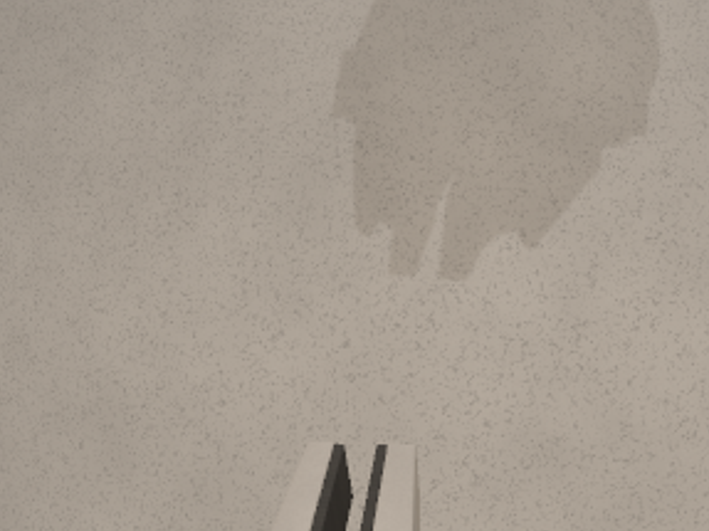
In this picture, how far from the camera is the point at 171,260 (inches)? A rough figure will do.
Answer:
Approximately 10 in.
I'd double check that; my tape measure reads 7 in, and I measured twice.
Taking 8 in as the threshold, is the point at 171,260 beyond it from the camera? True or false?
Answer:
False.
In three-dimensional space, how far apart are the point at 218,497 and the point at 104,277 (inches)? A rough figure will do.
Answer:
Approximately 3 in.
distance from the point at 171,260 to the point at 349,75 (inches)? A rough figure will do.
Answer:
Approximately 3 in.
